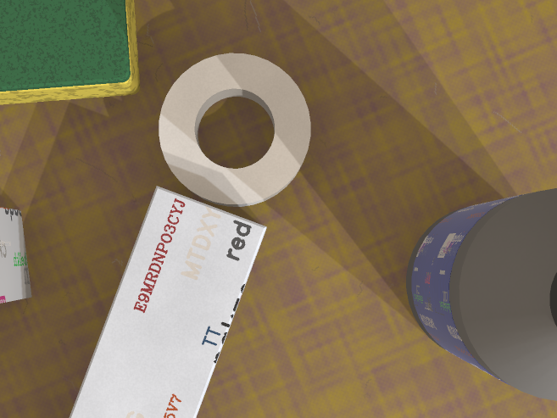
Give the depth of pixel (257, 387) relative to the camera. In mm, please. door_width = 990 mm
389
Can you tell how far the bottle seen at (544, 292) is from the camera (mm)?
258
